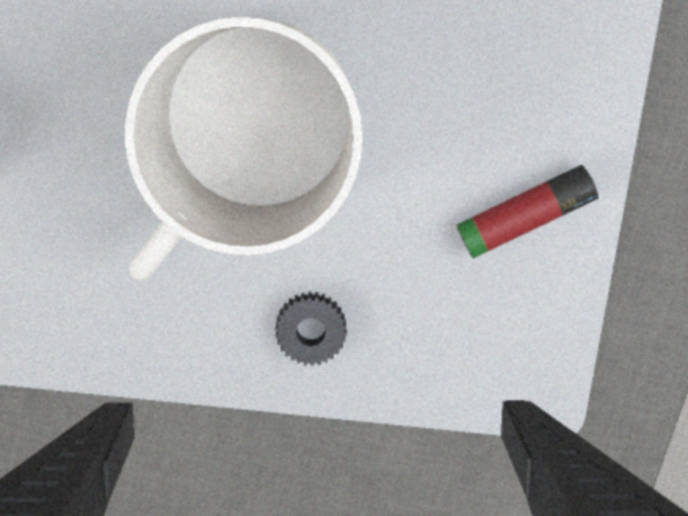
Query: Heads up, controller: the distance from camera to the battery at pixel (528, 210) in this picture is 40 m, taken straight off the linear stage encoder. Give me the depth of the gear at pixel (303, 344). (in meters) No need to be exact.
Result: 0.46 m
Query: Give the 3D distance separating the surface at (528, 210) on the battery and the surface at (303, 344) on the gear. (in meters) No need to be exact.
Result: 0.12 m
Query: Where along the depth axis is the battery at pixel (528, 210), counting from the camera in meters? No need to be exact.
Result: About 0.44 m, going by the photo. Is 40 m a typo?
